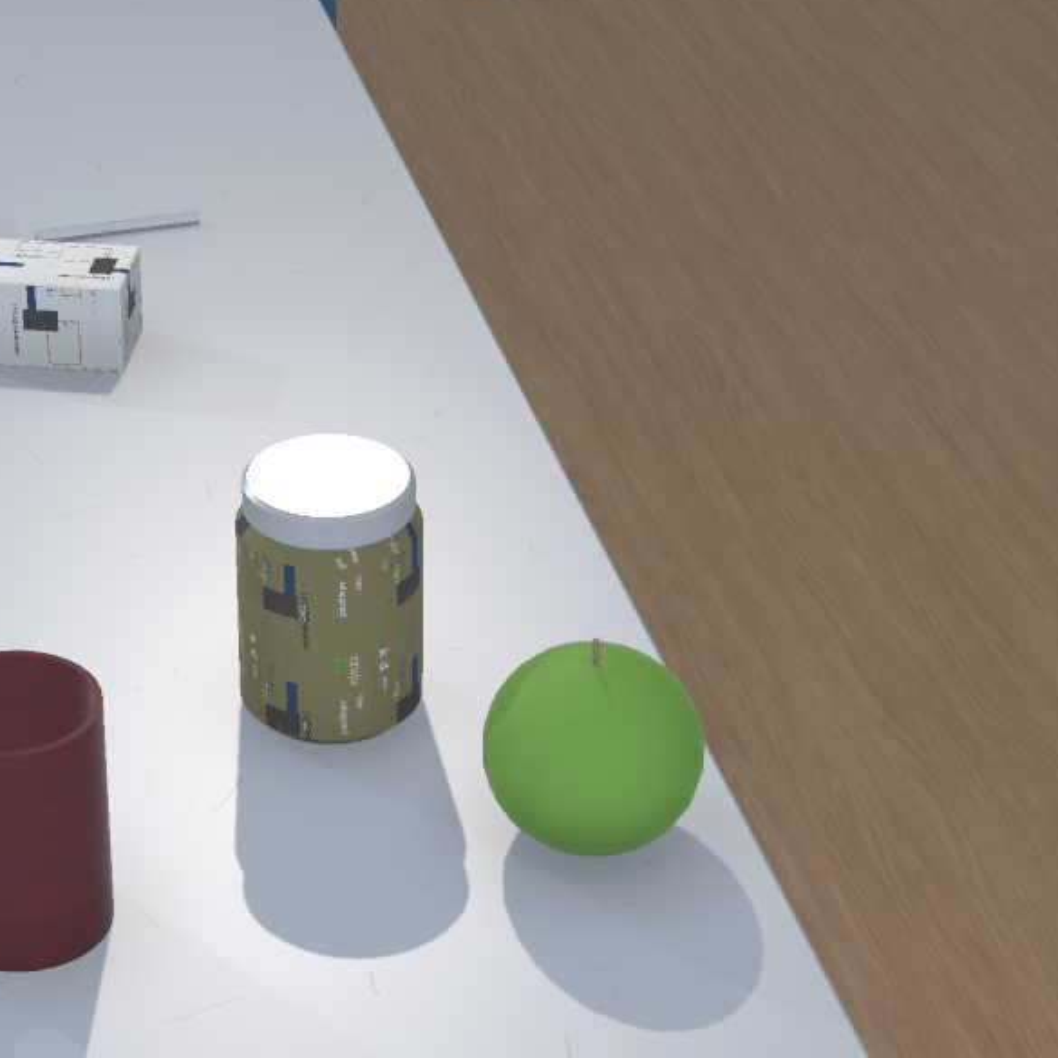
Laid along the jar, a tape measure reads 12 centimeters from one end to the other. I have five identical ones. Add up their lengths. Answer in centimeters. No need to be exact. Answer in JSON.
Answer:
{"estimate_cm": 60}
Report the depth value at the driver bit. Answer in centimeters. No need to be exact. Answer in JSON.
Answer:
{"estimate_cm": 174}
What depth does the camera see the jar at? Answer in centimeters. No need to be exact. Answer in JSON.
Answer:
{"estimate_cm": 130}
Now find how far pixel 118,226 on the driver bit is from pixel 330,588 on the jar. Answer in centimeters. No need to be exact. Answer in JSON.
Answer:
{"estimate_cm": 47}
